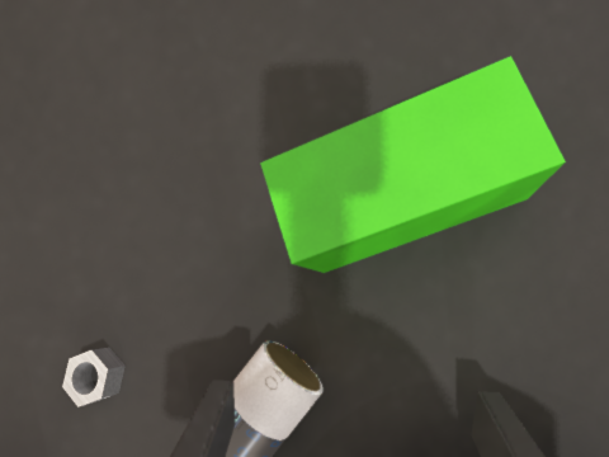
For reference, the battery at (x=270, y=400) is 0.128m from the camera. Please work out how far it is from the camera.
0.128m

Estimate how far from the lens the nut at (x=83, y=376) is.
0.173m

